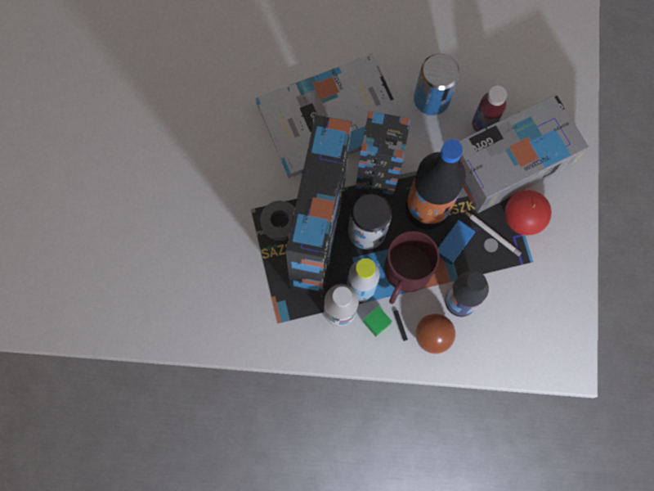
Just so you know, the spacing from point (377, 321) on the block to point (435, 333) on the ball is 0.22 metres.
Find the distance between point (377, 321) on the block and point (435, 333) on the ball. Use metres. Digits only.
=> 0.22
